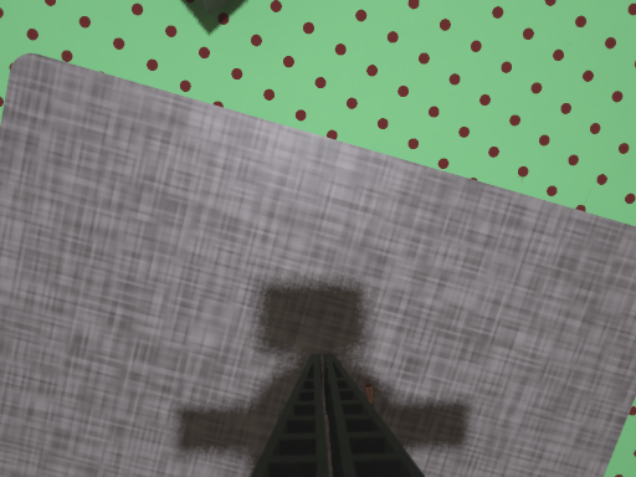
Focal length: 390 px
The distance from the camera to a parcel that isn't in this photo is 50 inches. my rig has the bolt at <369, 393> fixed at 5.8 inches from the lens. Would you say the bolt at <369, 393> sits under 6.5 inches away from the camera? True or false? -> true
